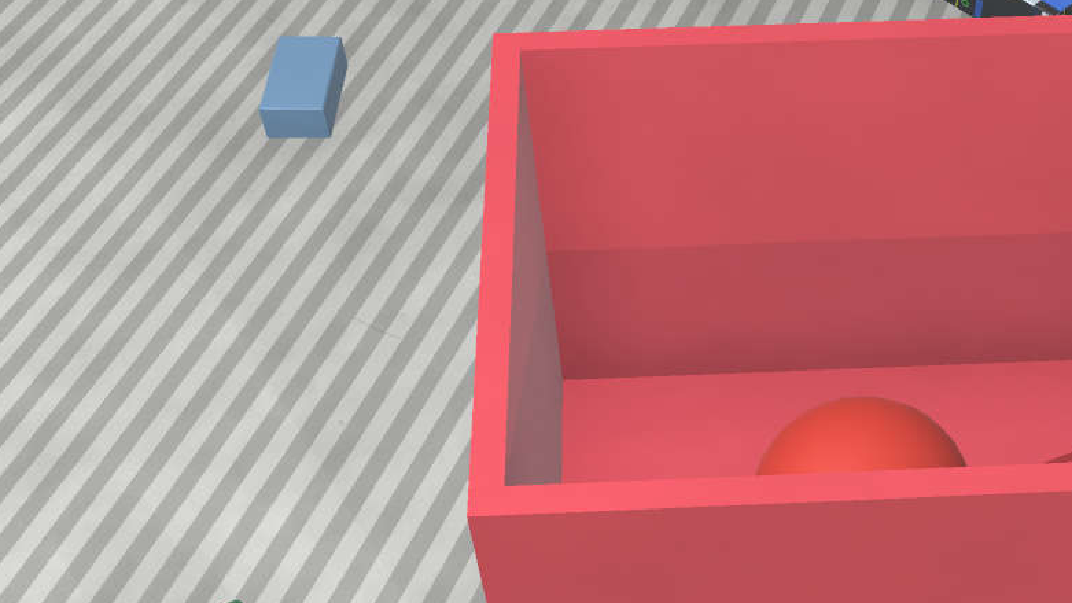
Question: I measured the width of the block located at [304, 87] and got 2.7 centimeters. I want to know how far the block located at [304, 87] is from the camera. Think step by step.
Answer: Physical size ≈ 2.7 cm (given)
Endpoints: (268, 78), (339, 95)
Apparent size = √((339 − 268)² + (95 − 78)²) = 73 px
Focal length ≈ 1550 px
Depth = focal length × physical size / apparent size = 1550 × 2.7 / 73 = 57.3 cm
